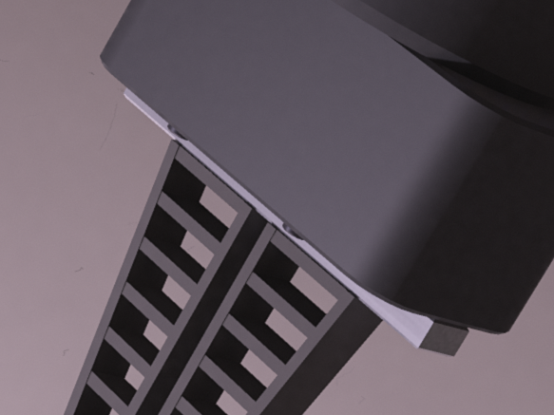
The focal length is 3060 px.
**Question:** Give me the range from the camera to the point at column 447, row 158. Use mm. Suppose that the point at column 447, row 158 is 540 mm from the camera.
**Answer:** 540 mm

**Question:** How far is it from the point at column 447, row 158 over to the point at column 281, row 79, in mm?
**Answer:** Around 42 mm

